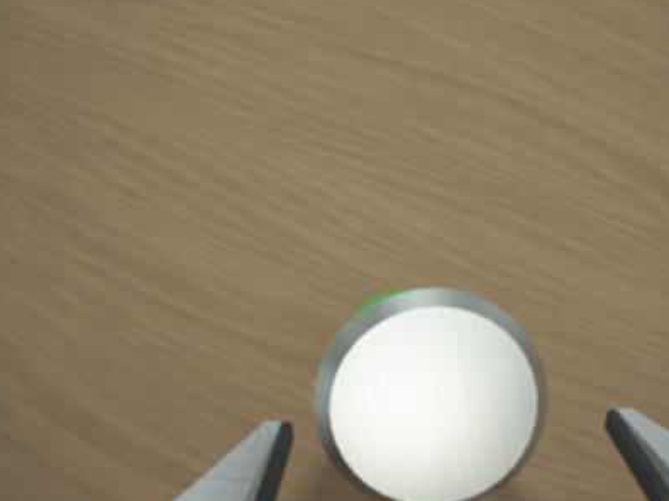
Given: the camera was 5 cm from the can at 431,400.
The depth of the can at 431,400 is 5 cm.
